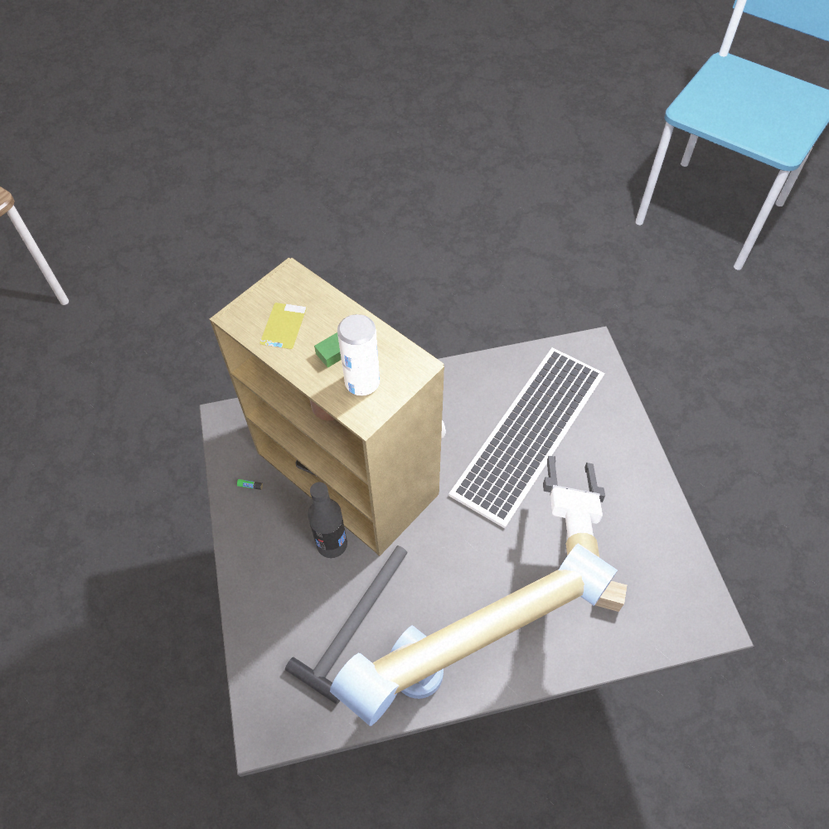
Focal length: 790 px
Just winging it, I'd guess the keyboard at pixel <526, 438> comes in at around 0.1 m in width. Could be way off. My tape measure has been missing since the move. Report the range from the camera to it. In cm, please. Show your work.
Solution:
Physical size ≈ 12.8 cm
Opposite edges: (502, 418), (553, 452)
Size in the image = √((553 - 502)² + (452 - 418)²) = 61 px
Distance from the camera = focal length × physical size / size in the image = 790 × 12.8 / 61 = 165.8 cm
